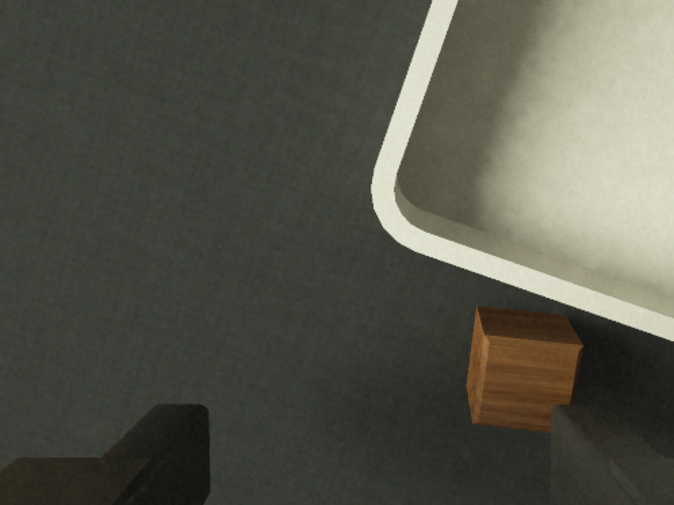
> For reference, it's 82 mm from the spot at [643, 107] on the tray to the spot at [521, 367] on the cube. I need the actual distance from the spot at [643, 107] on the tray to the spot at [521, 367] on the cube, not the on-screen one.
82 mm.
